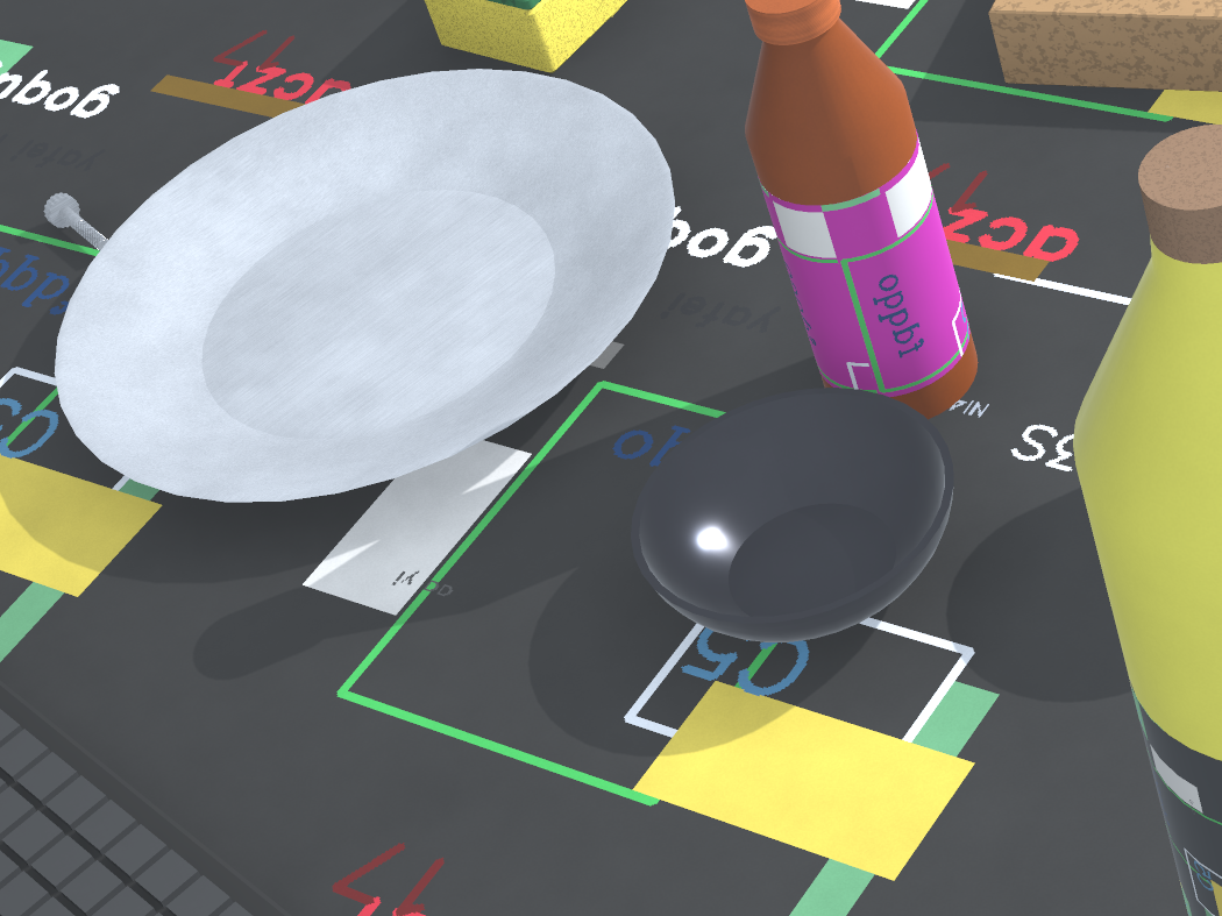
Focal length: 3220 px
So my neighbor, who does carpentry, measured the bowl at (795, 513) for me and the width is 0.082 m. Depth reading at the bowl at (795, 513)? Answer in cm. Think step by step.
Real span = 8.2 cm (from the question)
Edges: (636, 561), (952, 471)
Span in the image = √((952 - 636)² + (561 - 471)²) = 329 px
Distance from the camera = focal length × real span / span in the image = 3220 × 8.2 / 329 = 80.3 cm
